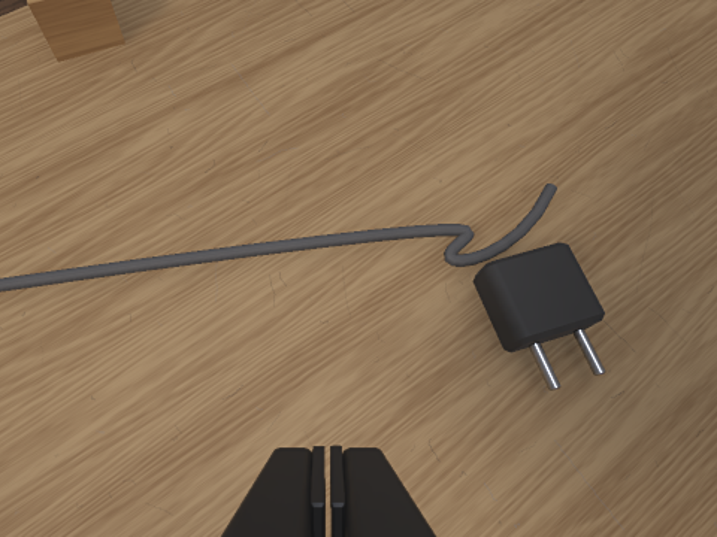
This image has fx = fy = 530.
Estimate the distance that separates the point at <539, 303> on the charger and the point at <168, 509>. ~15.1 centimeters
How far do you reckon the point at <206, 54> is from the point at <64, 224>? Straight line: 10.7 centimeters.
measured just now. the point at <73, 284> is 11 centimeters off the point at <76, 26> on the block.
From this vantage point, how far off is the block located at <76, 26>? That's 20.9 centimeters.
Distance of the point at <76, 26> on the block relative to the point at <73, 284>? The stated value is 11 centimeters.
